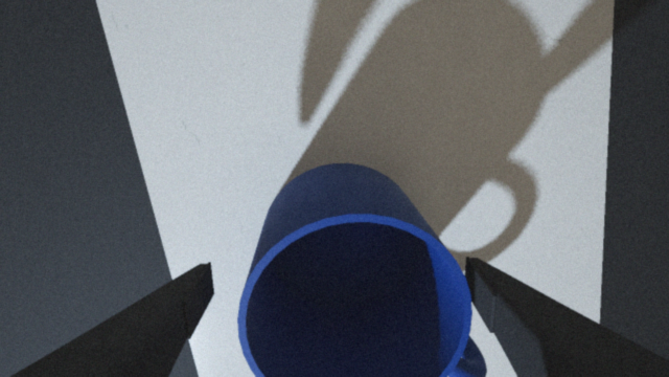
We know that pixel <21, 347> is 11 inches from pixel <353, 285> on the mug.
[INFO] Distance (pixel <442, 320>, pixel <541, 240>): 5.6 inches
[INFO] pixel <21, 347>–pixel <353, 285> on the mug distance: 11 inches
